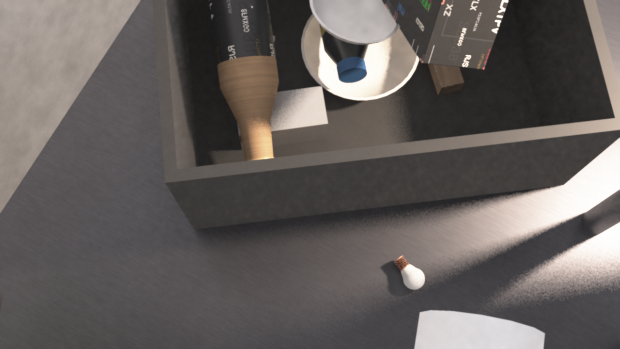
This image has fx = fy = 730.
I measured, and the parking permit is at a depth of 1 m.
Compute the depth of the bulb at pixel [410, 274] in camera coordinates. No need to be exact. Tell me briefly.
Roughly 0.74 m from the viewpoint.

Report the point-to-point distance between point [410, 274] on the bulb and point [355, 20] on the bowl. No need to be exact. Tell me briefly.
Approximately 0.26 m.

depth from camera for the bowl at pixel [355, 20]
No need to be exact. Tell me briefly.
0.74 m, roughly.

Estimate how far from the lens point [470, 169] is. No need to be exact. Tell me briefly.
Maybe 0.69 m.

